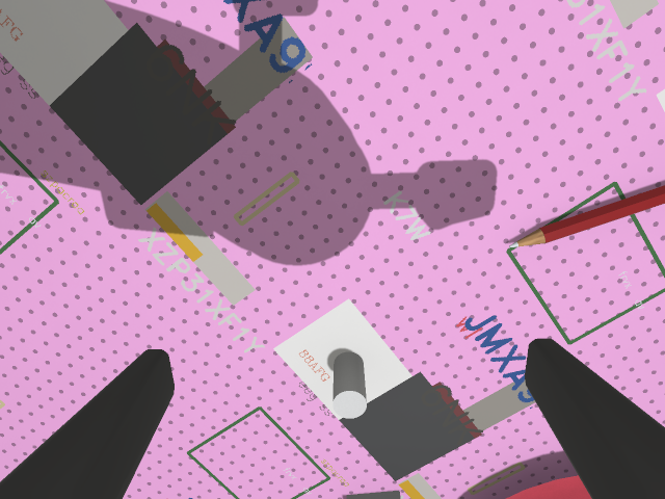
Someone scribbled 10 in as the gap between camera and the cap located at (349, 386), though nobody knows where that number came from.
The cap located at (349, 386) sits 8 in from the camera.
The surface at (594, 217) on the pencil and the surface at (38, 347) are 11 in apart.
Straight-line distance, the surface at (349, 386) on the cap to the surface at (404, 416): 2 in.
